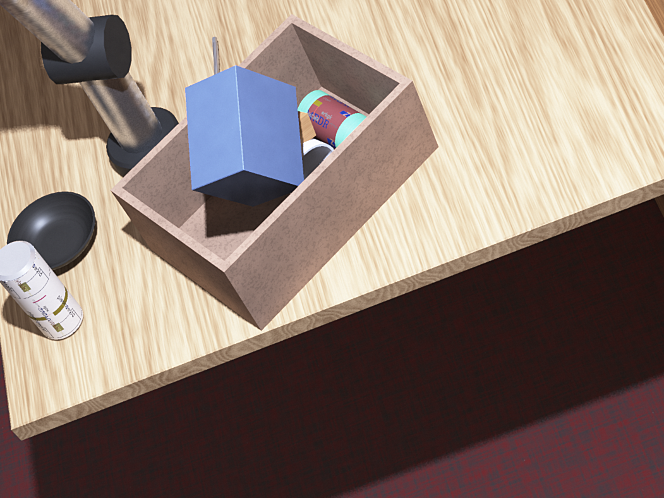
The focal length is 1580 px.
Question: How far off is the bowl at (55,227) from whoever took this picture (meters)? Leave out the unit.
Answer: 1.93

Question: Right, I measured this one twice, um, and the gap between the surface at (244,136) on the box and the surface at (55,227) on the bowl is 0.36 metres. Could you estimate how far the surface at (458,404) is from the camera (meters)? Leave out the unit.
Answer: 2.38

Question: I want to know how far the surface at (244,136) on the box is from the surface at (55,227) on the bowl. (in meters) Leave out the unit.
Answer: 0.36

